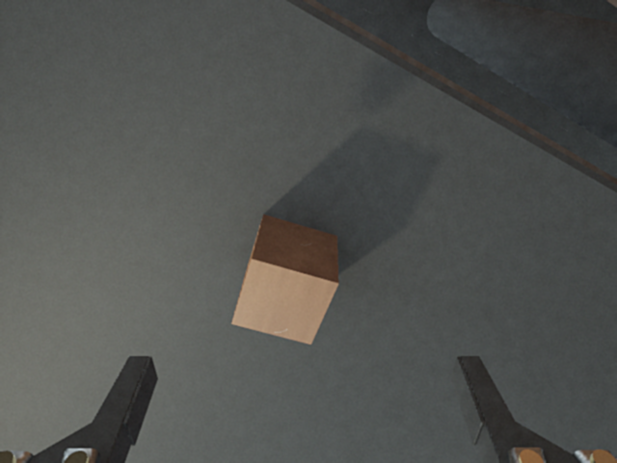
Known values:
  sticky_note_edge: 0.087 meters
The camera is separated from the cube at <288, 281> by 0.13 meters.
